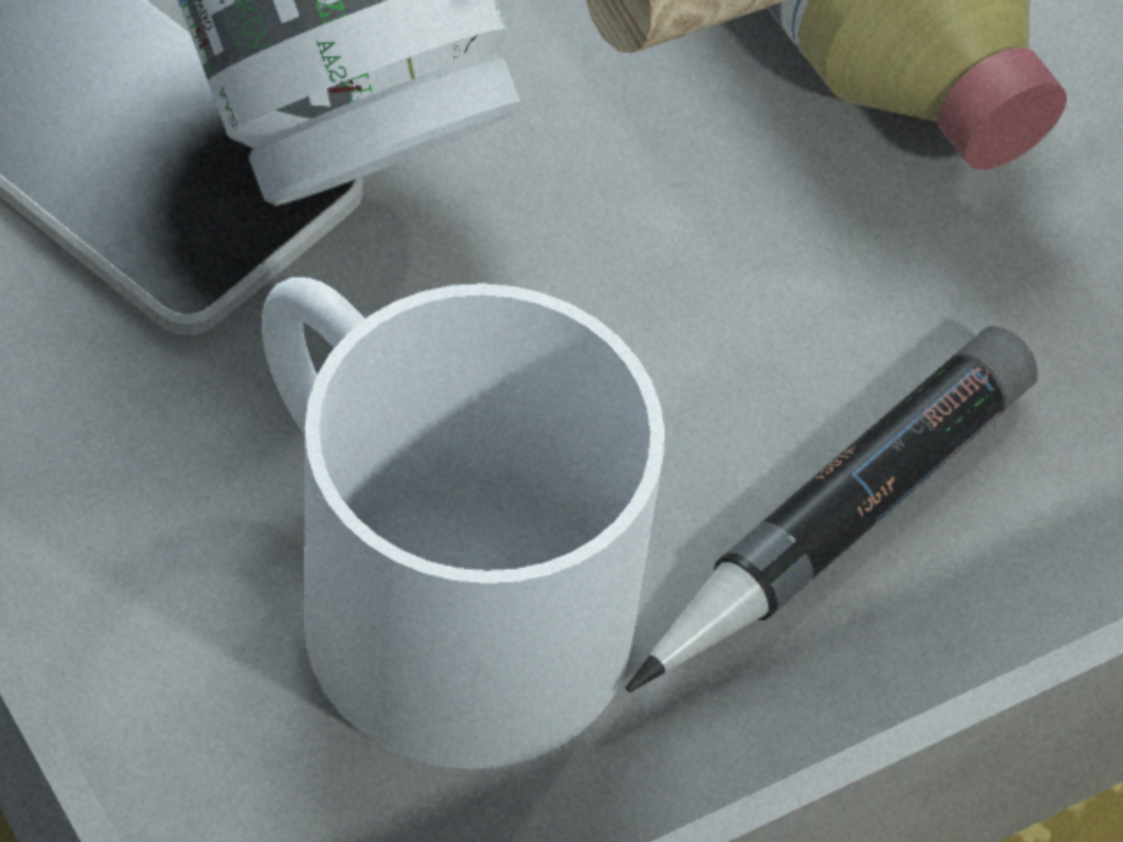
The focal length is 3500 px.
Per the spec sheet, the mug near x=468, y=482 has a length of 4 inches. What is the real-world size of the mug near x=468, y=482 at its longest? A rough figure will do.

4 inches

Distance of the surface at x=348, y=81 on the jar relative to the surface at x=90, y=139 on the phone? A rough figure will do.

4 inches

